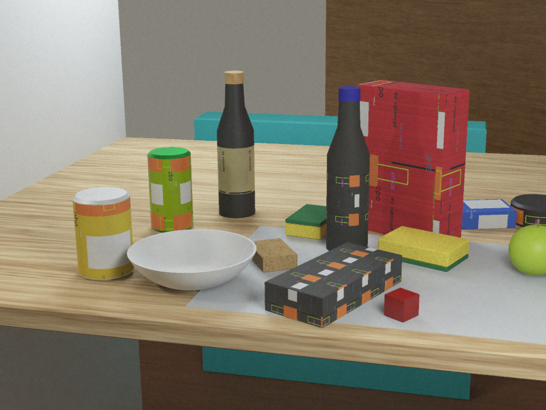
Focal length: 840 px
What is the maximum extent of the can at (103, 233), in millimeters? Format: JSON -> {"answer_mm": 124}
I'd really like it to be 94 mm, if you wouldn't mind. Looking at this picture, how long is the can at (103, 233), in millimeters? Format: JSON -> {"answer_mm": 124}
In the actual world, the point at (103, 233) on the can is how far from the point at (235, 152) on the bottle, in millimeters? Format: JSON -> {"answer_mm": 319}
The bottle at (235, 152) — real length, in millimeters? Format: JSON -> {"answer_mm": 234}
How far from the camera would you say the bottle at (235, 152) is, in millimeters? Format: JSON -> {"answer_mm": 1325}
